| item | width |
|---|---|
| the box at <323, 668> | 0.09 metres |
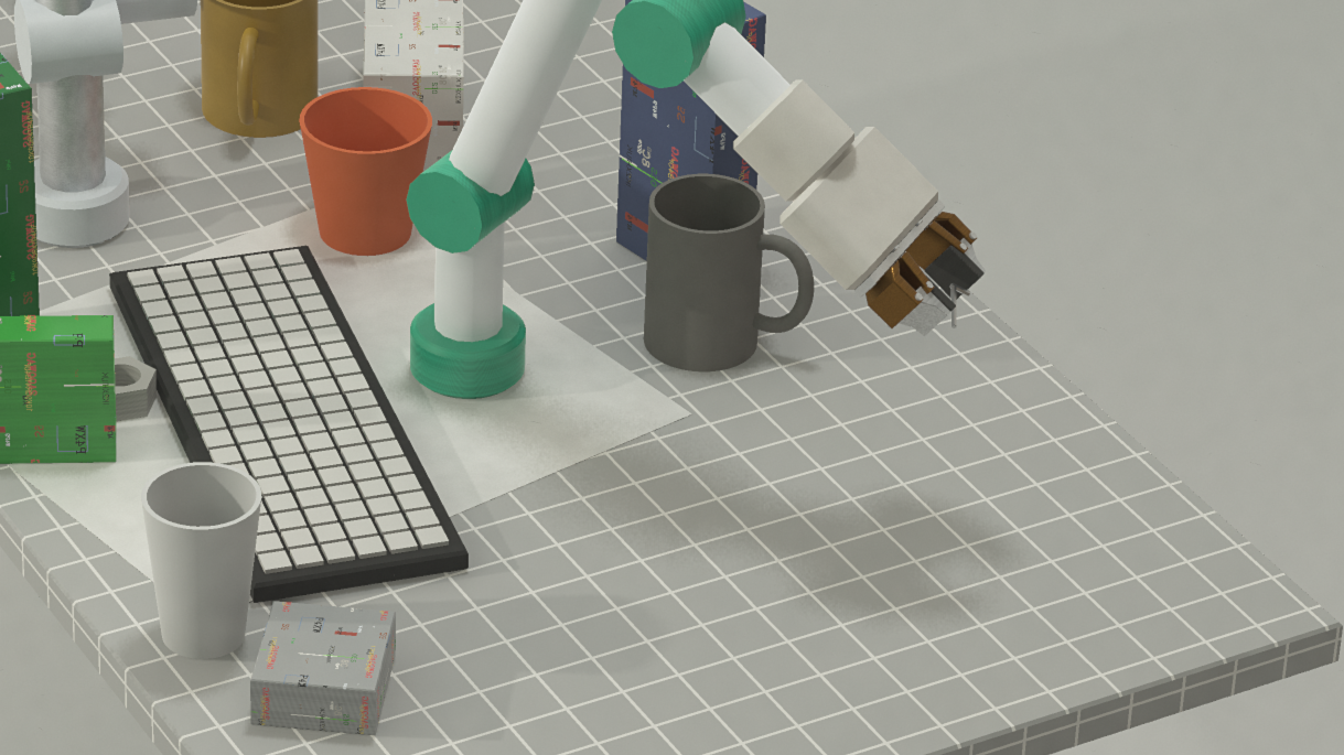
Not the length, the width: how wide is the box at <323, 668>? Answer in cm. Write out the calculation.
Real size: about 9.0 cm (as stated)
Answer: 9.0 cm
